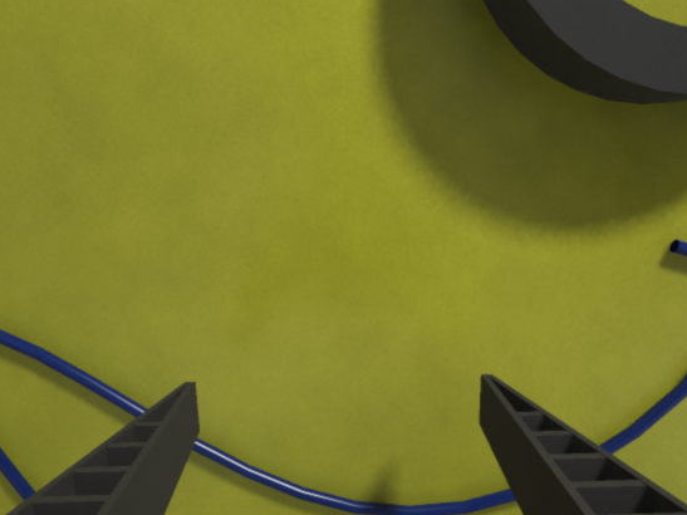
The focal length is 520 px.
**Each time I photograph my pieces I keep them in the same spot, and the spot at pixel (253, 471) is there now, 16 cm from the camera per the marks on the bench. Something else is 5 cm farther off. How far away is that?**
21 cm.

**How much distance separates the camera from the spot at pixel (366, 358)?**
15.5 cm.

